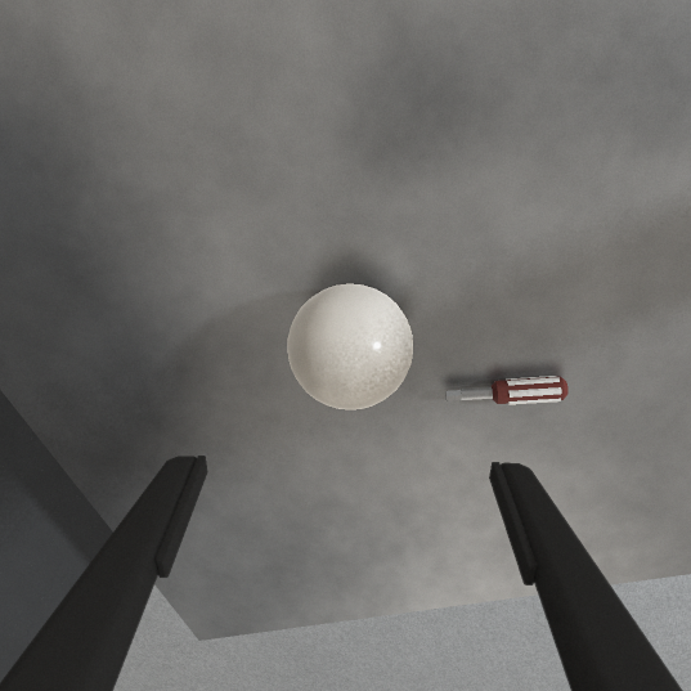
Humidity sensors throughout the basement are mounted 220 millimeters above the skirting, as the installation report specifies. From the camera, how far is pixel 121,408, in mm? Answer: around 402 millimeters
